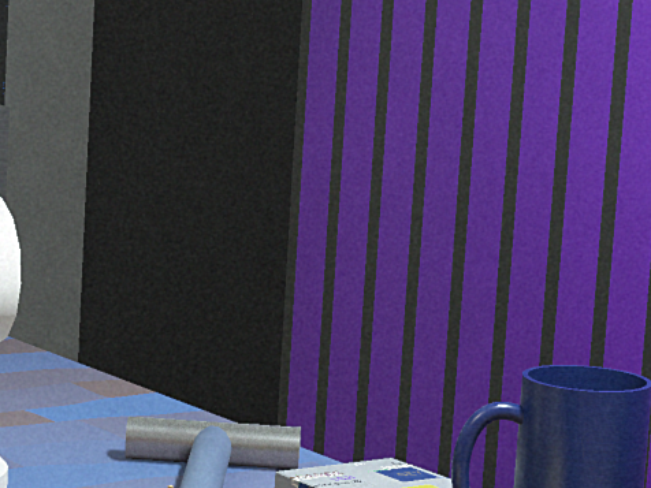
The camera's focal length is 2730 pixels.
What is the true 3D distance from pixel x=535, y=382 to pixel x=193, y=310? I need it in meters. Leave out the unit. 4.3
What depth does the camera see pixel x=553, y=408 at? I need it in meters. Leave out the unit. 1.5
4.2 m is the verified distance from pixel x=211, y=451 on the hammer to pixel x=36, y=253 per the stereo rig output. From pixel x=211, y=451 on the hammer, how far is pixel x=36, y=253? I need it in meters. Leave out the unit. 4.2
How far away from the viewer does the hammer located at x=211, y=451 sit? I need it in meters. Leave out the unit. 1.6
